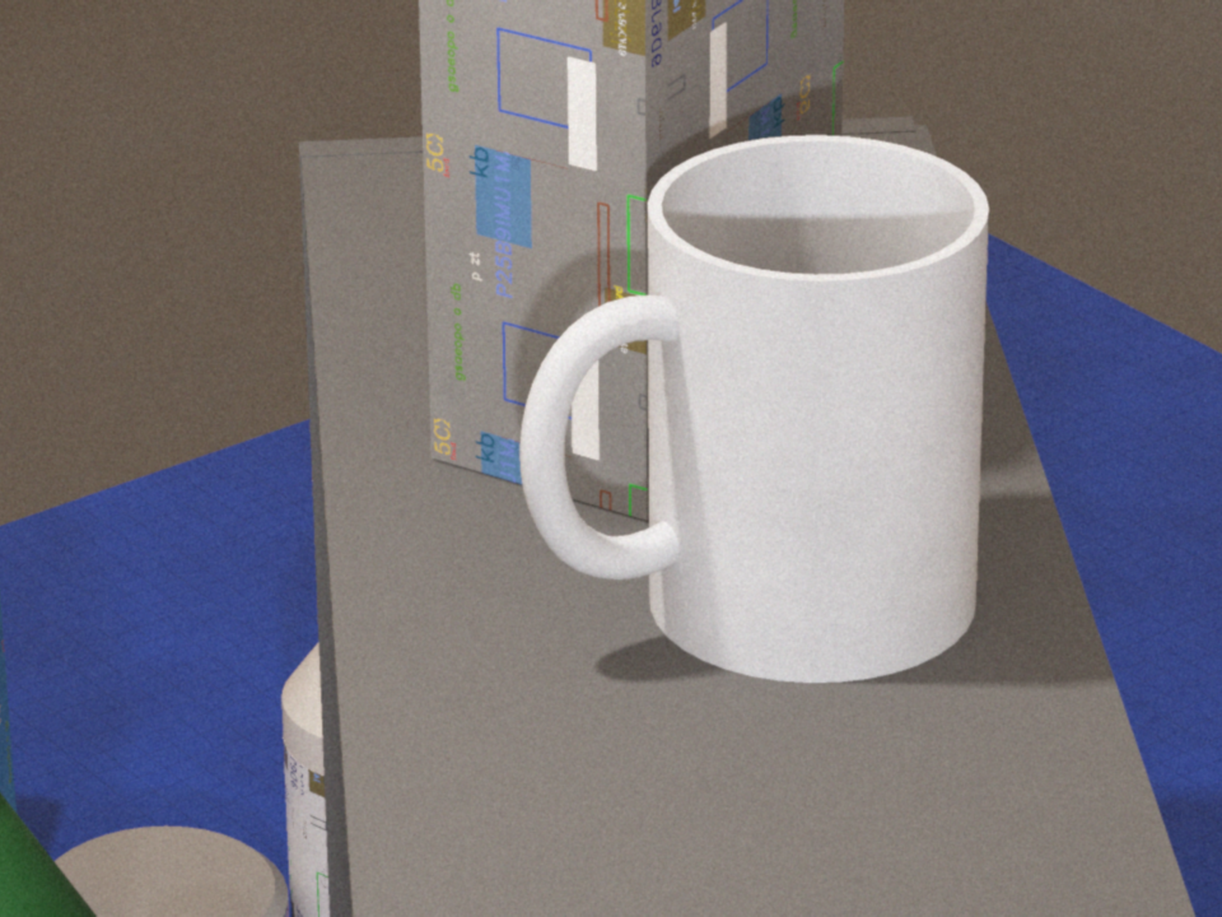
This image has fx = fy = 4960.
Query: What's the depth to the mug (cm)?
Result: About 110.3 cm.
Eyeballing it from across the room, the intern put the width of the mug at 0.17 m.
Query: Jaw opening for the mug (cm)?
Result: That'd be about 10.5 cm.
